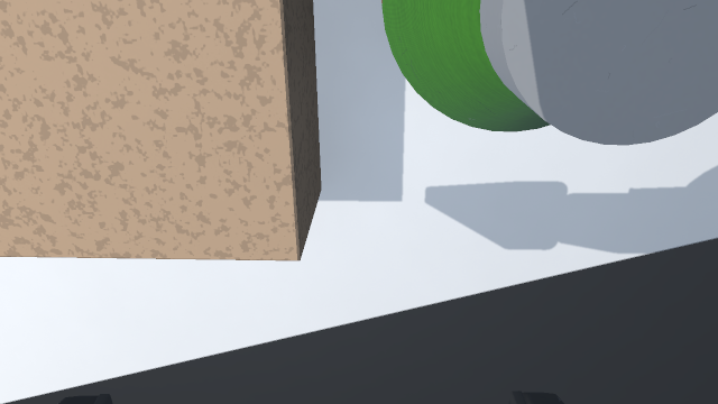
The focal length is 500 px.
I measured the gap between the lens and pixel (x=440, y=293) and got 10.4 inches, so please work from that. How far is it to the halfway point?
5.2 inches
